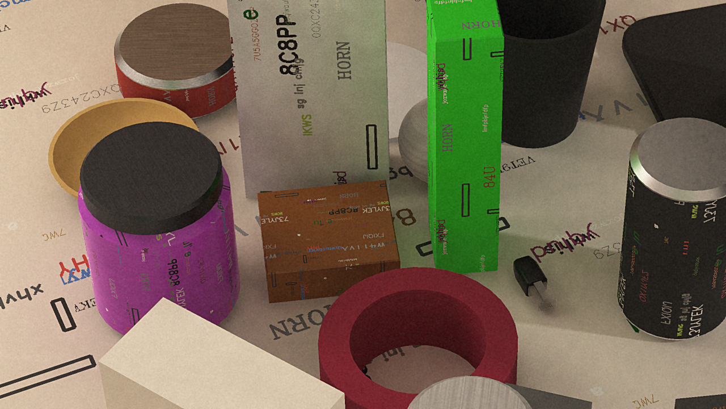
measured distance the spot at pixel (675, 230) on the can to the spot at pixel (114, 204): 30.9cm.
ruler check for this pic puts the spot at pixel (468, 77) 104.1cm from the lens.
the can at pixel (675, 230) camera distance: 104.4cm.
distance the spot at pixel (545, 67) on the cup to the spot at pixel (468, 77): 12.7cm.
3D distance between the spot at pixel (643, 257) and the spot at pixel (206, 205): 22.9cm.
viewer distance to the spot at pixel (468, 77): 104.1cm.
